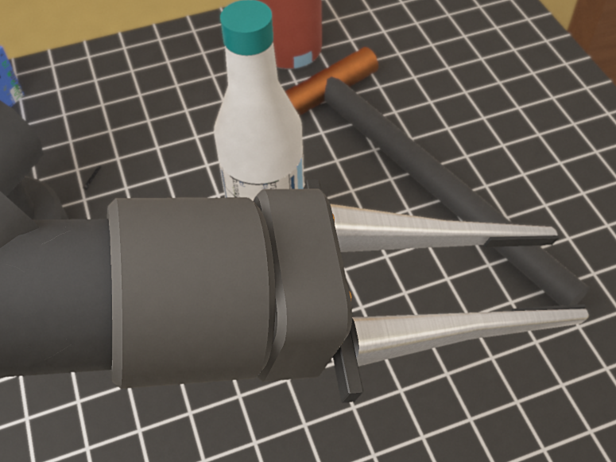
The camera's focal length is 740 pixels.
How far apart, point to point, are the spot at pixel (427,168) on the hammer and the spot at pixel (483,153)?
Approximately 7.2 cm.
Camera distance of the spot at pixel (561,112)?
Approximately 69.6 cm.
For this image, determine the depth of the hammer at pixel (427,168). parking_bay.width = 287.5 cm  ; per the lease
Approximately 62.7 cm.
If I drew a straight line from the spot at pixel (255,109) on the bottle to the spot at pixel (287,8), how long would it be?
Approximately 24.5 cm.
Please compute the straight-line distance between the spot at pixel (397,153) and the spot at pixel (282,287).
Approximately 40.1 cm.
